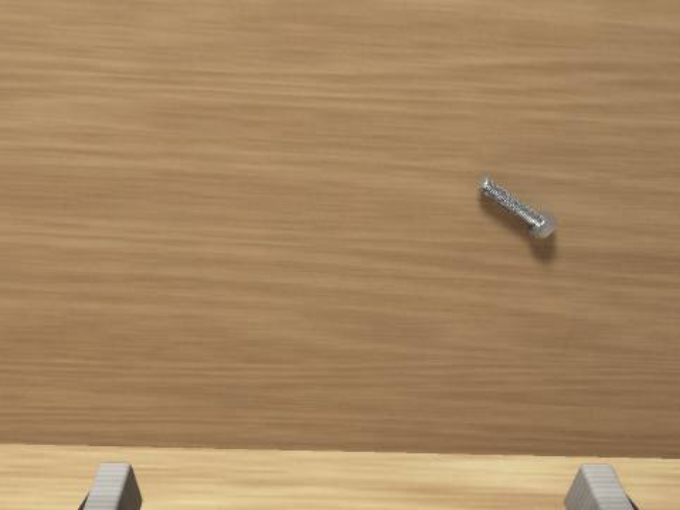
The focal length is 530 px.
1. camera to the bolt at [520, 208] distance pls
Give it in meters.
Roughly 0.222 m
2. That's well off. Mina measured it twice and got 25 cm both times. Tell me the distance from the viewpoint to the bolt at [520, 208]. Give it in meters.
0.25 m
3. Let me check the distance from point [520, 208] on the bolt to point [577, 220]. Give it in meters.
Roughly 0.037 m
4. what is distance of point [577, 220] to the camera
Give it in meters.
Roughly 0.266 m
